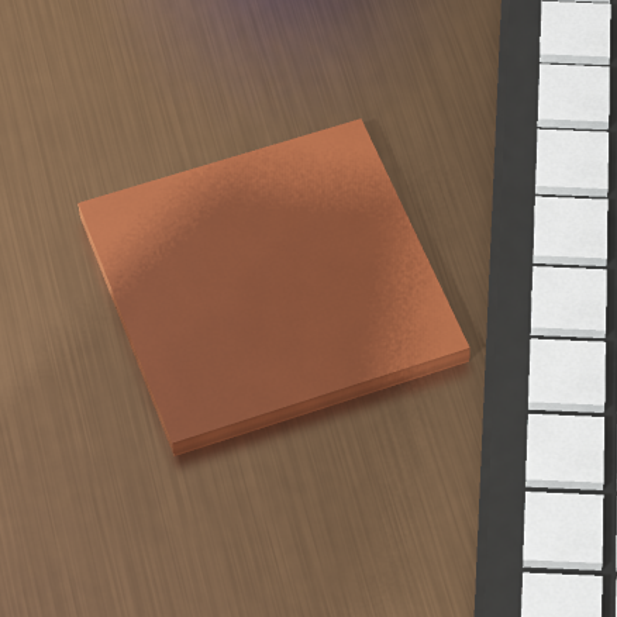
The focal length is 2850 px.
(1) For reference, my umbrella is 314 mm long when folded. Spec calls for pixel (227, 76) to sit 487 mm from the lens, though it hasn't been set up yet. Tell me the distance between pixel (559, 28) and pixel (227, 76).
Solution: The distance is about 80 mm.
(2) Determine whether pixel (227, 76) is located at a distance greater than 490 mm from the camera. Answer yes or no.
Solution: yes
